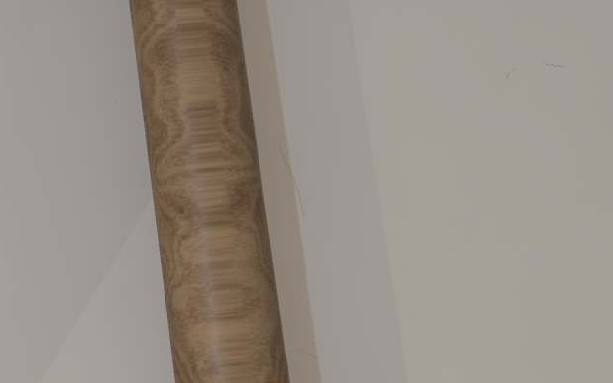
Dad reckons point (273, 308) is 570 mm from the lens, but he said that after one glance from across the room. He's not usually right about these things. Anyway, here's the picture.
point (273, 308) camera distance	372 mm
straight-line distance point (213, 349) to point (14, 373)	50 mm
